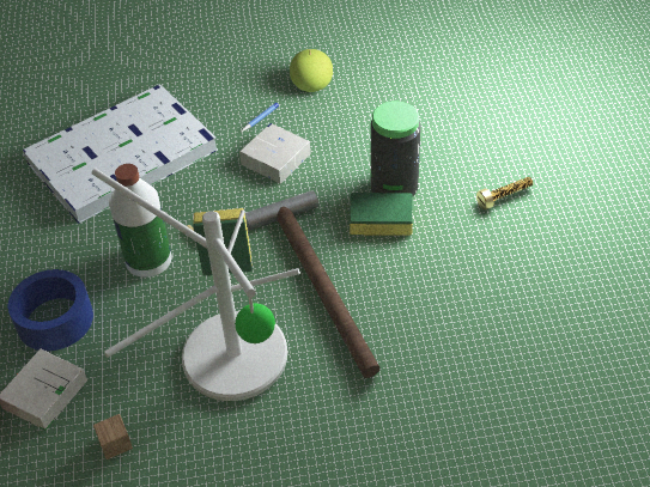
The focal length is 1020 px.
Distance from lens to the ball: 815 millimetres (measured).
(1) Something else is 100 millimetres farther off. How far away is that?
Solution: 915 millimetres
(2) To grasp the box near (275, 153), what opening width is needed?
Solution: 64 millimetres
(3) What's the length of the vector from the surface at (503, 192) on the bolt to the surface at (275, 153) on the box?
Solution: 270 millimetres
